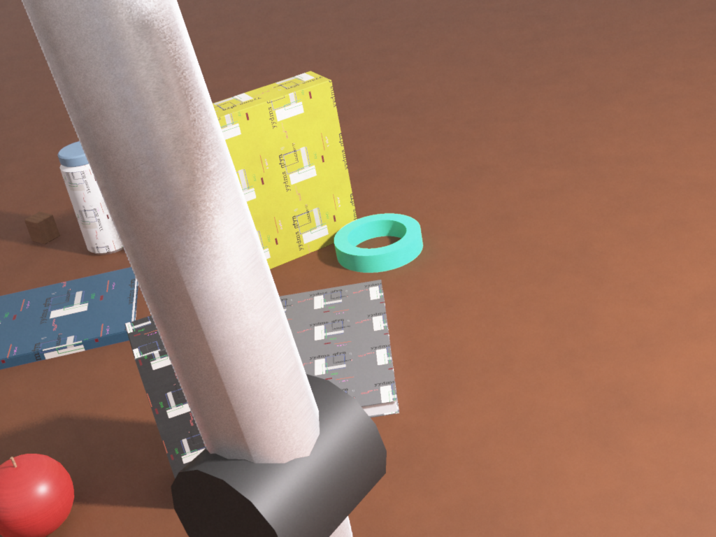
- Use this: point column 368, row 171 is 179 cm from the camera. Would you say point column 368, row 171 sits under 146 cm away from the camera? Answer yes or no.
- no
